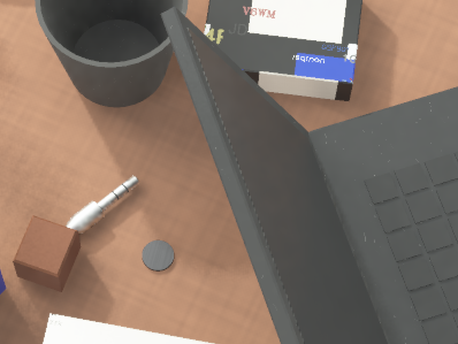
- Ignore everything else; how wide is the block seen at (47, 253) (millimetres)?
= 32
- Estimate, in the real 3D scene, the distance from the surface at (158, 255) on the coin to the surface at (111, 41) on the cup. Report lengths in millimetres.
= 144
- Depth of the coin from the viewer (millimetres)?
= 940
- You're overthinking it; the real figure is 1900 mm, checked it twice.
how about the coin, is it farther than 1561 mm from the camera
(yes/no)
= Yes
